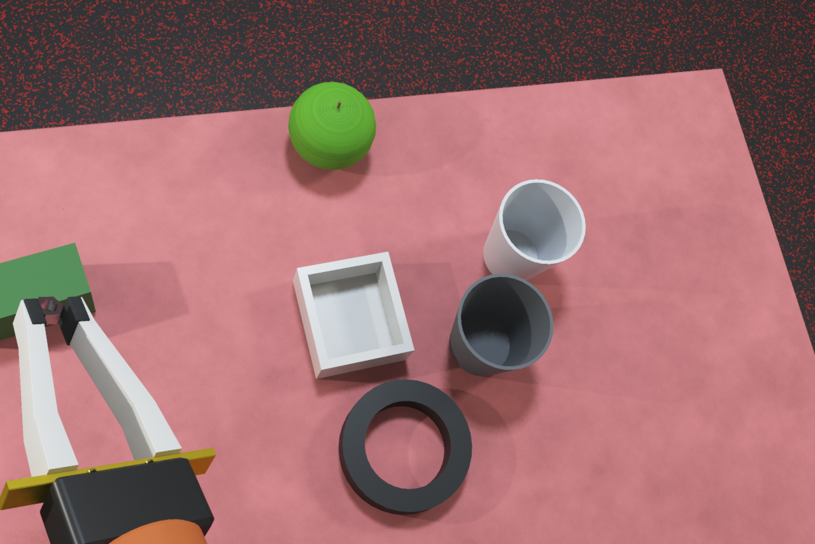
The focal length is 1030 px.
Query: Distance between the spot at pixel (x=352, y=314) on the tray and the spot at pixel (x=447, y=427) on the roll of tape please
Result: About 13.4 centimeters.
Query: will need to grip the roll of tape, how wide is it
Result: About 11.7 centimeters.
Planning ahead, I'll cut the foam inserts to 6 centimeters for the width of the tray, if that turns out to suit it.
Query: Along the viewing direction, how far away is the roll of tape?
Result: About 90.2 centimeters.
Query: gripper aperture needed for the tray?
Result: About 8.9 centimeters.
